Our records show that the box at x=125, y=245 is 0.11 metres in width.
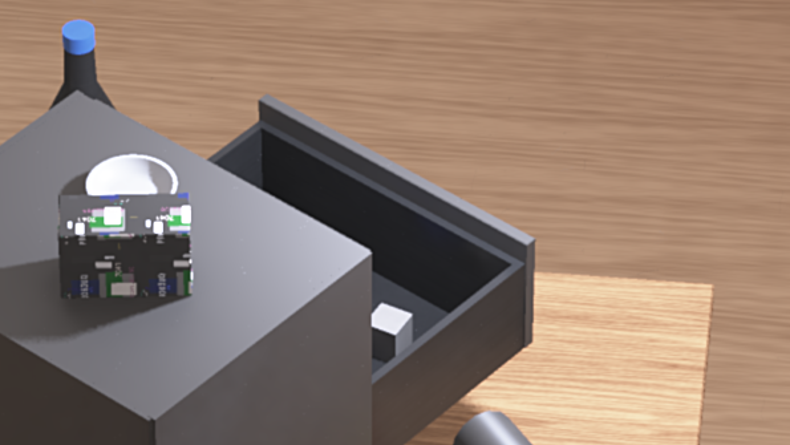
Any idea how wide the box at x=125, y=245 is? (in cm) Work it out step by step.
True span ≈ 11.0 cm (your figure)
No estimate is needed, so the answer is 11.0 cm.
